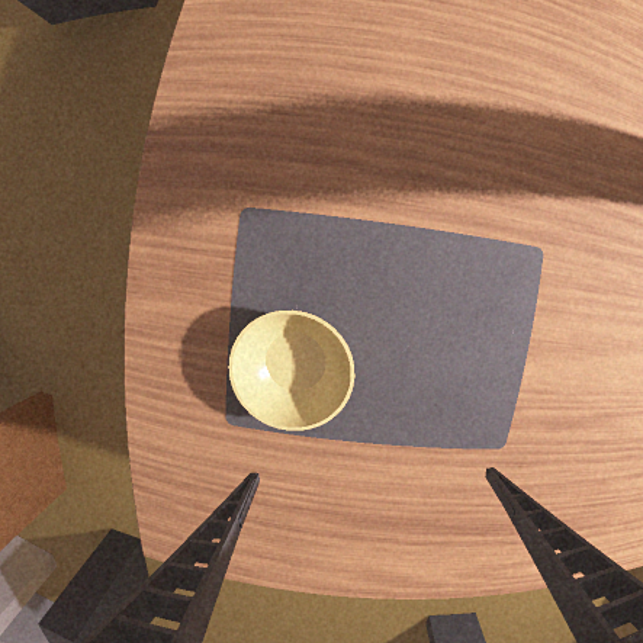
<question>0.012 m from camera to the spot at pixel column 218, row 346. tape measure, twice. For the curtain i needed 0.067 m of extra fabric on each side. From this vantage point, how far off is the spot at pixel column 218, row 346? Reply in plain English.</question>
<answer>About 0.355 m, going by the photo. Is 0.012 m a typo?</answer>
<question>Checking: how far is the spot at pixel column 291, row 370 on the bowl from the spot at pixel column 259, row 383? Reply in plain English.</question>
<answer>Somewhere around 0.031 m.</answer>
